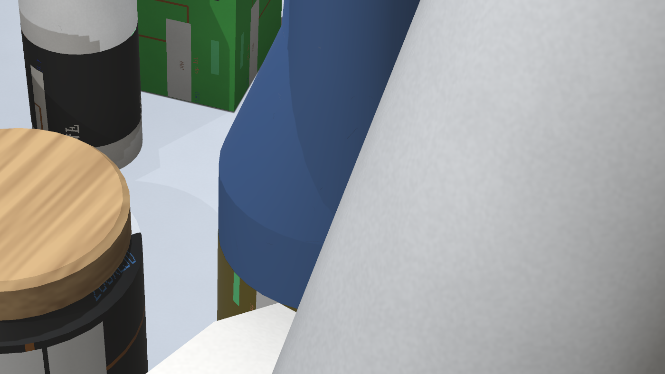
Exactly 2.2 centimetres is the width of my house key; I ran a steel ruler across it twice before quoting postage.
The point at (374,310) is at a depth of 16 centimetres.
